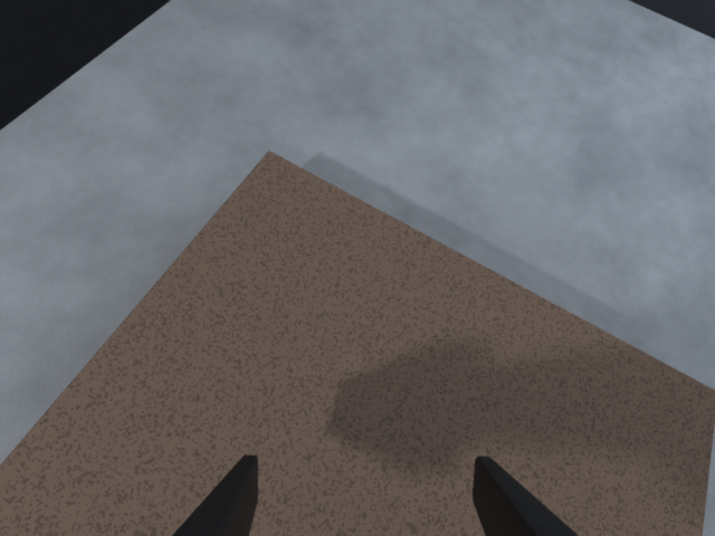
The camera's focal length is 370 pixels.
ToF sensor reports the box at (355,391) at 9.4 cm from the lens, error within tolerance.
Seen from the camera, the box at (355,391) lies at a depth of 9.4 cm.
